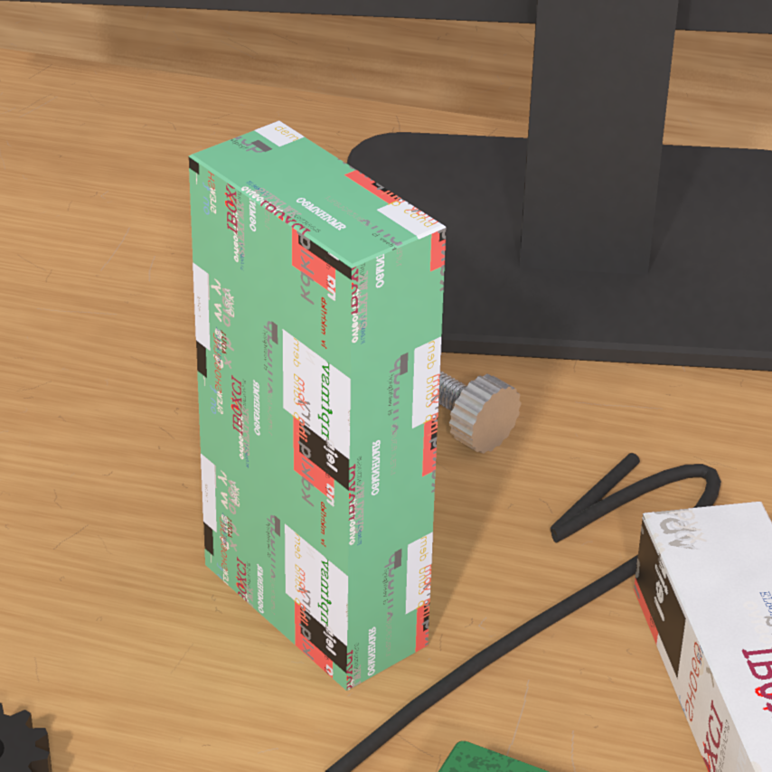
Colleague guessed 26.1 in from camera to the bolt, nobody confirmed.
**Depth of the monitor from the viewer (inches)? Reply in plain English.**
It's roughly 34.9 in from the lens.

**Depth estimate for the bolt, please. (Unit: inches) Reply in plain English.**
31.7 in or so.

